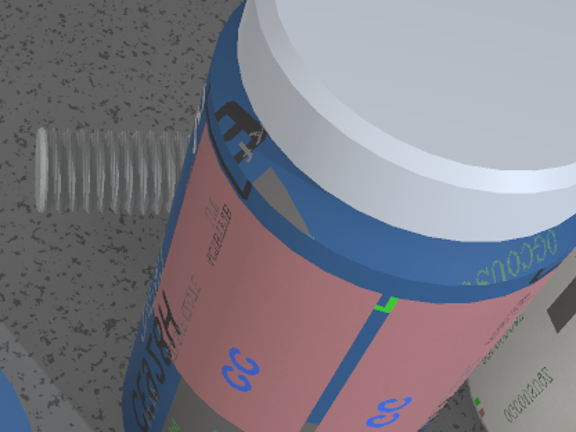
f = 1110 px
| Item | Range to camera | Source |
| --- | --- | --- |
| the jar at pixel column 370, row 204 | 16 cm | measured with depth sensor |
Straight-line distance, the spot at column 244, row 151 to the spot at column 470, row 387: 15.2 cm.
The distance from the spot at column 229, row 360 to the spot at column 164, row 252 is 2.8 cm.
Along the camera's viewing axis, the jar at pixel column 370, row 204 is 16 cm out.
